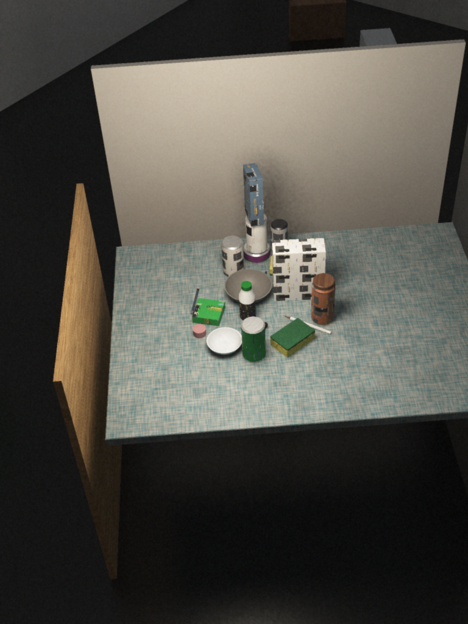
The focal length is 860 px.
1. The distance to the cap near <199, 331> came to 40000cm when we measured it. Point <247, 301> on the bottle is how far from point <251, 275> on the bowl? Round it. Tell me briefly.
Approximately 20cm.
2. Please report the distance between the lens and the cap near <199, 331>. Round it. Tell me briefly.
That 40000cm doesn't fit this picture. I'd estimate 247cm.
